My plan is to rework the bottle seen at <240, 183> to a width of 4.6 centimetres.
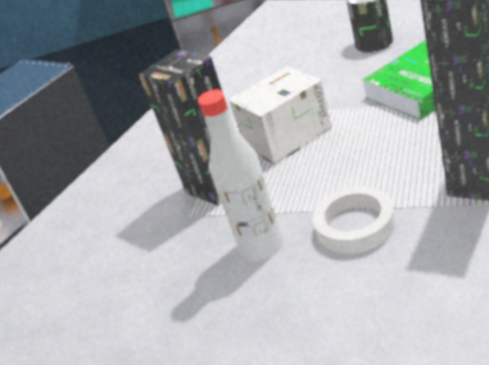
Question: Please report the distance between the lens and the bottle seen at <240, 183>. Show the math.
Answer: True size ≈ 5.7 cm
Opposite edges: (214, 183), (259, 168)
Apparent size = √((259 − 214)² + (183 − 168)²) = 47 px
Focal length ≈ 710 px
Depth = focal length × true size ÷ apparent size = 710 × 5.7 ÷ 47 = 86.1 cm
